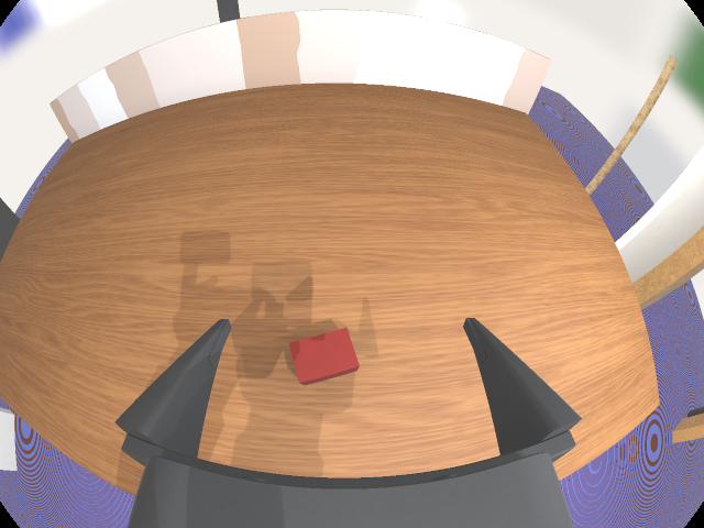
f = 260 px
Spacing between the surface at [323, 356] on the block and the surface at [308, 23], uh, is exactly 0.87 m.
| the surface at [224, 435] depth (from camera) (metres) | 0.27 |
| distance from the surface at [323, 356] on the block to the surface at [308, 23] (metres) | 0.87 |
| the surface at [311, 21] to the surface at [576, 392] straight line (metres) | 1.09 |
